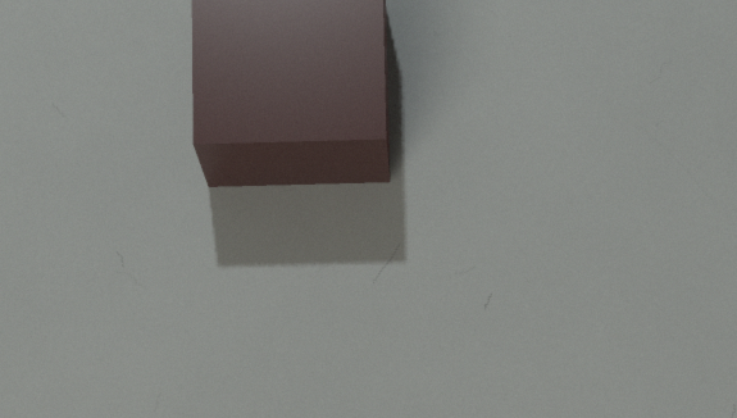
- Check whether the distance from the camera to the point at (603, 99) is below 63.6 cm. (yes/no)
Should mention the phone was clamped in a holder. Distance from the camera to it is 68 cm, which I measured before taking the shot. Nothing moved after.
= no
